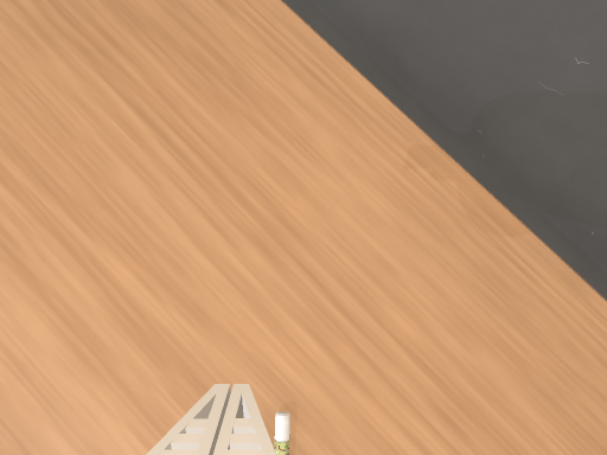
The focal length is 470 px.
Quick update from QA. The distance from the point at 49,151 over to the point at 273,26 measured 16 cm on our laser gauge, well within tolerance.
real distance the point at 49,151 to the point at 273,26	16 cm
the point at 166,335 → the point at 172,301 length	1.9 cm
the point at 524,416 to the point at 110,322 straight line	24 cm
